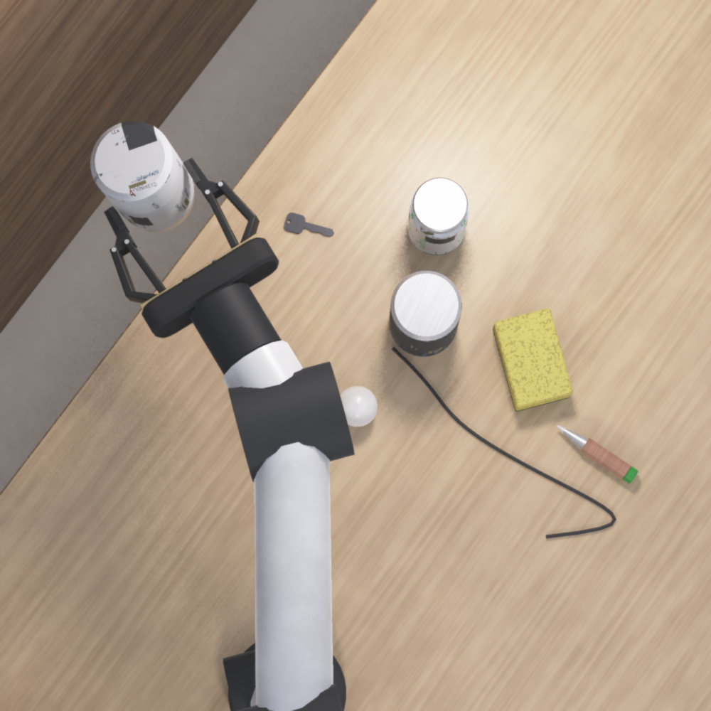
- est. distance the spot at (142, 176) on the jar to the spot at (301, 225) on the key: 0.31 meters
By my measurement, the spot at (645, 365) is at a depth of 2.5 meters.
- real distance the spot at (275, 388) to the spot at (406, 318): 0.24 meters
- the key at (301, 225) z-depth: 2.52 meters
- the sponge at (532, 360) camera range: 2.47 meters
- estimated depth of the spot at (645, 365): 2.5 meters
